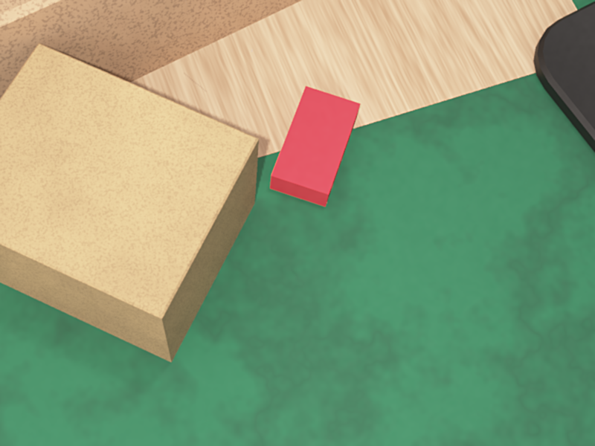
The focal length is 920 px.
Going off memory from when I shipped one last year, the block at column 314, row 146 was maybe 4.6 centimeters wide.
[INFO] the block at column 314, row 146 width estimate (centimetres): 2.6
